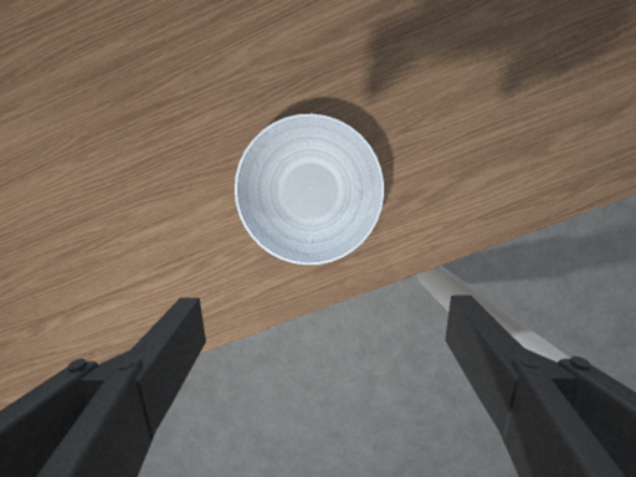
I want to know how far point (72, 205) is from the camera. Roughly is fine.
That's 48 cm.
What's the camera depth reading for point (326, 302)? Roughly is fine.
Around 50 cm.
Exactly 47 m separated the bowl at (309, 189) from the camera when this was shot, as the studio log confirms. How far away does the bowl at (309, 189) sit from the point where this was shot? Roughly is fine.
That 47 m doesn't fit this picture. I'd estimate 47 cm.
